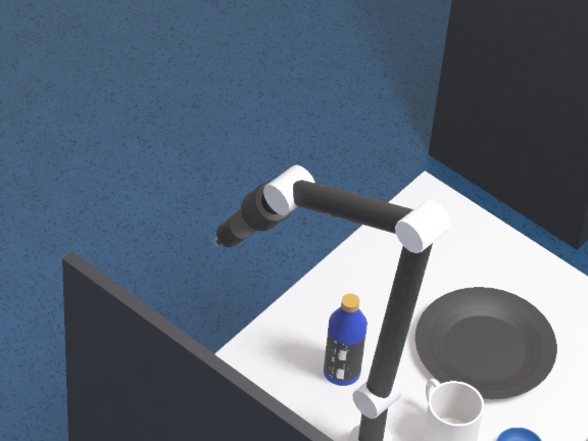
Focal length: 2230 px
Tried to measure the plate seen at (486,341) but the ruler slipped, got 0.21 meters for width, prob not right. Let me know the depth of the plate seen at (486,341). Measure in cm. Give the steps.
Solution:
Physical size ≈ 24.1 cm
Edge pixels: (420, 317), (552, 366)
Size in pixels = √((552 - 420)² + (366 - 317)²) = 141 px
Distance = focal length × physical size / size in pixels = 2230 × 24.1 / 141 = 381.2 cm
